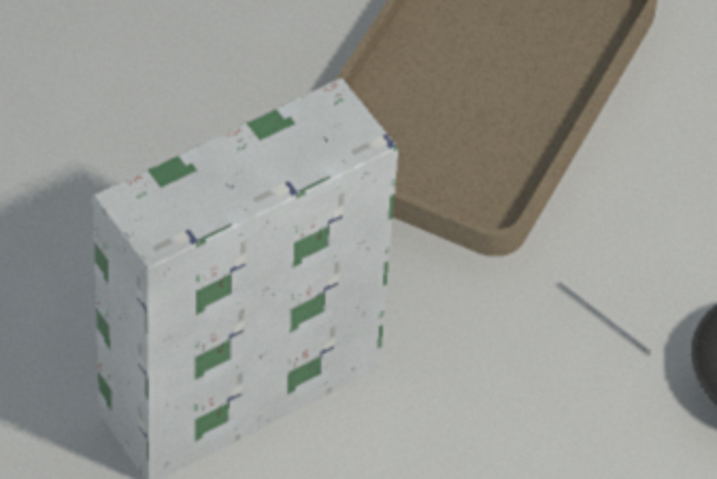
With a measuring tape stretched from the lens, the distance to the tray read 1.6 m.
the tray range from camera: 1.6 m
